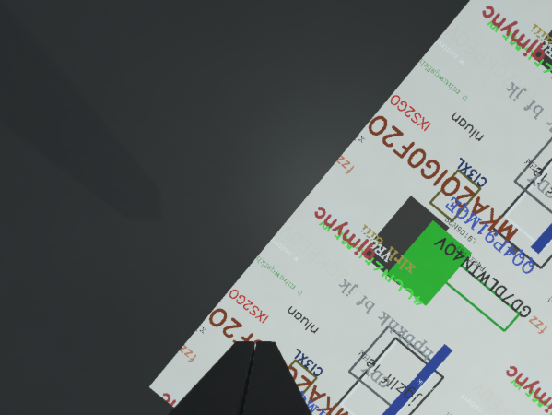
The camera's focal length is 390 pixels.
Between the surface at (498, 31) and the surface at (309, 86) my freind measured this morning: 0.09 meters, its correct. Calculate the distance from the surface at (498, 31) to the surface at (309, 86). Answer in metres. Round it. 0.09 meters
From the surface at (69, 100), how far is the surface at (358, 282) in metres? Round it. 0.16 meters
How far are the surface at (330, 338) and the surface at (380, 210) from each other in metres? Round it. 0.07 meters
